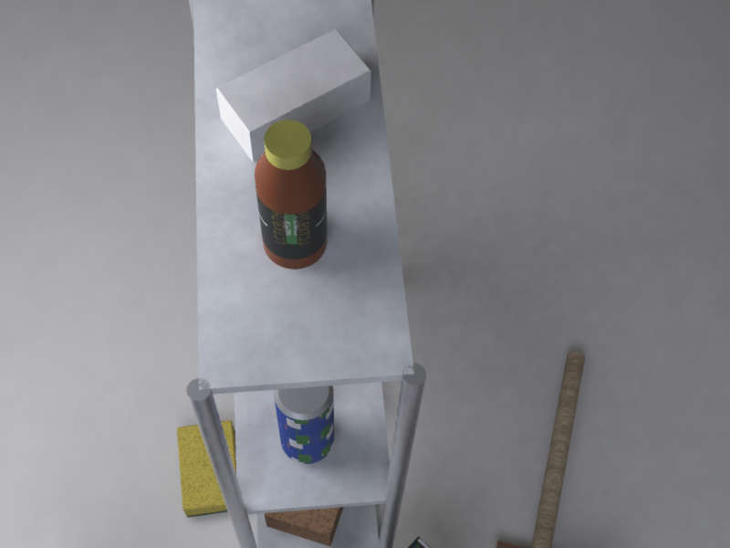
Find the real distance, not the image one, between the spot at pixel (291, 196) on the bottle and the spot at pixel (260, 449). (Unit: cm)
That's roughly 42.1 cm.
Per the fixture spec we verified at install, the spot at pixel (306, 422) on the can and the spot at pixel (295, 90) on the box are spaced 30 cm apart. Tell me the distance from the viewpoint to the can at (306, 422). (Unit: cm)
It's 93.8 cm away.
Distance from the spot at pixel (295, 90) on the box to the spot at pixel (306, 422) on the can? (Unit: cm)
30 cm
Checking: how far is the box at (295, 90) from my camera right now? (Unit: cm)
Depth: 81.3 cm.
